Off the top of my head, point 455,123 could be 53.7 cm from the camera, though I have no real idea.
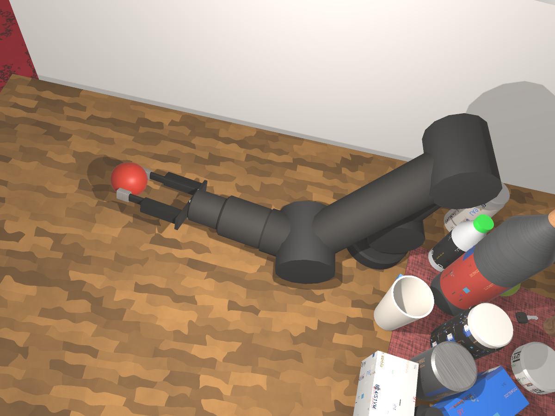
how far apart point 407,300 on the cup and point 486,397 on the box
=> Just about 18.7 cm.
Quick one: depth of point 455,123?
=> 65.4 cm from the camera.
